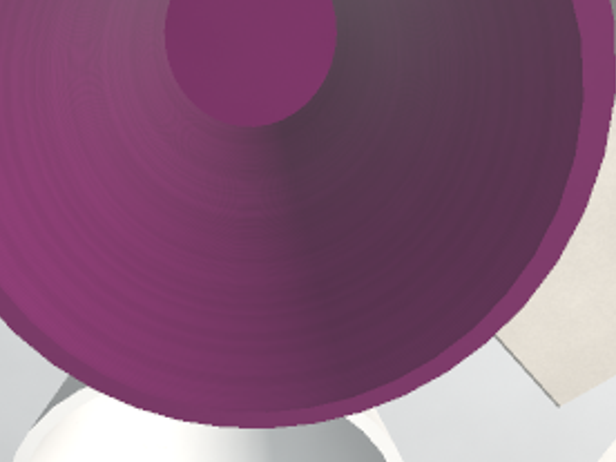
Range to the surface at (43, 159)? about 83 mm
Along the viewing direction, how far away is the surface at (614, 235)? about 137 mm
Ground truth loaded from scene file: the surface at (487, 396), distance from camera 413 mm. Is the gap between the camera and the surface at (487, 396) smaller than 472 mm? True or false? true
